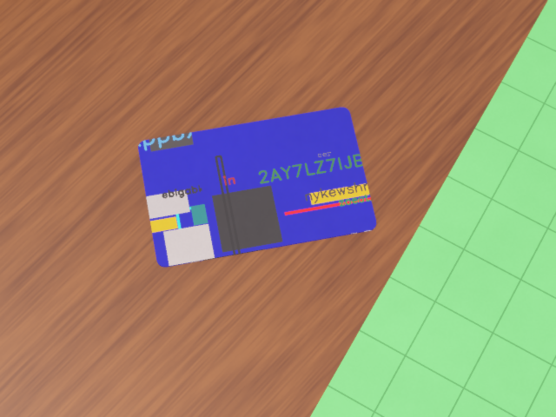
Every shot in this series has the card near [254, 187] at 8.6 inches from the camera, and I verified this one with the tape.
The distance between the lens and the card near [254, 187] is 8.6 inches.
